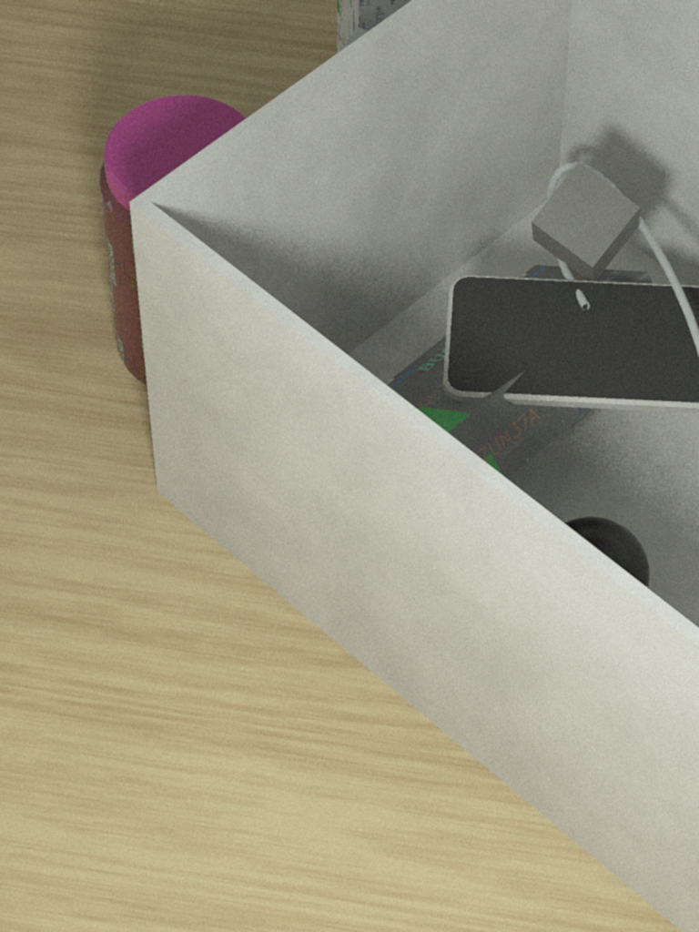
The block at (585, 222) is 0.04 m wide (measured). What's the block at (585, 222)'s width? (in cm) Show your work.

Physical size ≈ 4.0 cm (given)
No estimate is needed, so the answer is 4.0 cm.
